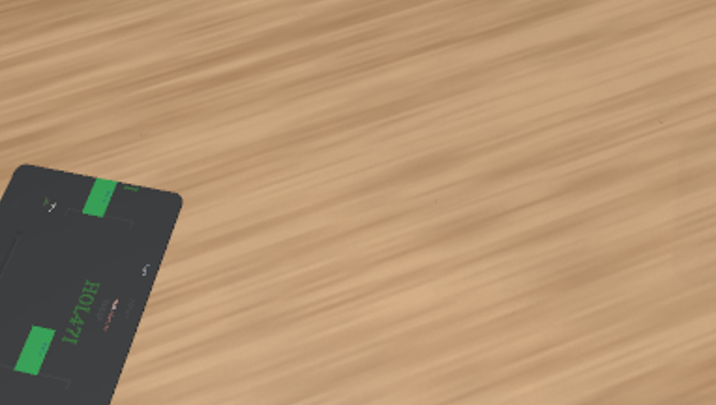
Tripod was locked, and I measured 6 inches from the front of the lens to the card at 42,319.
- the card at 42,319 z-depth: 6 inches
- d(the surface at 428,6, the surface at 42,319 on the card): 4.8 inches
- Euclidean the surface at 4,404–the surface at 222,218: 2.3 inches
